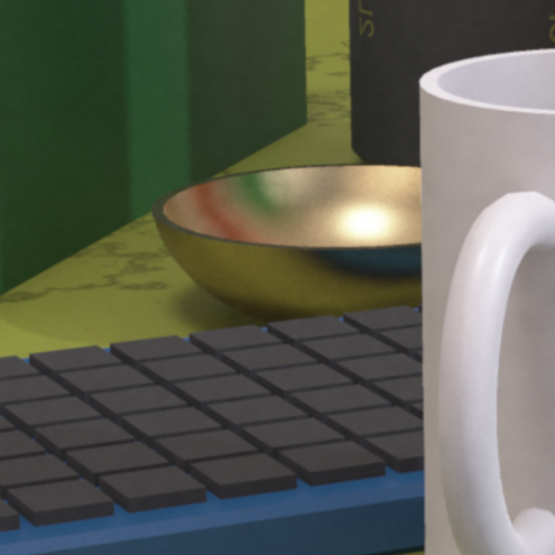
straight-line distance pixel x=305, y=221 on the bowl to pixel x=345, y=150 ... 162 mm
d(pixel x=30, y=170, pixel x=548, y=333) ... 325 mm
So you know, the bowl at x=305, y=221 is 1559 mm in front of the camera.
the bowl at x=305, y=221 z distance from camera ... 1559 mm
